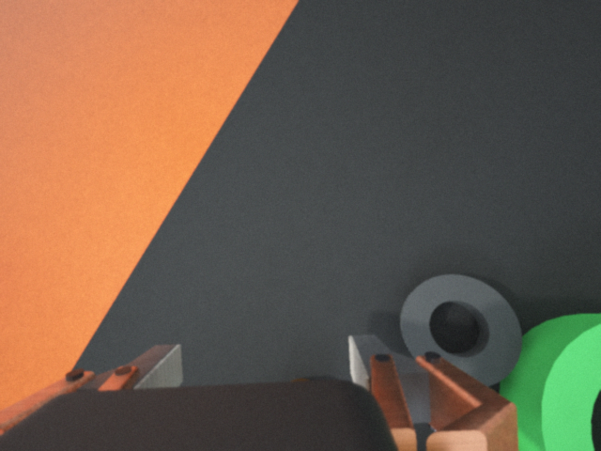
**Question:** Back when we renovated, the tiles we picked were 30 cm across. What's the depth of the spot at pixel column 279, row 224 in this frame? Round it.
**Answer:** Around 24 cm.

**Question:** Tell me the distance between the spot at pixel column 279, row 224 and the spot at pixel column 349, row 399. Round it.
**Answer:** Around 20 cm.

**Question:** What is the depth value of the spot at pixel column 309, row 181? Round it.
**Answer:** Around 24 cm.

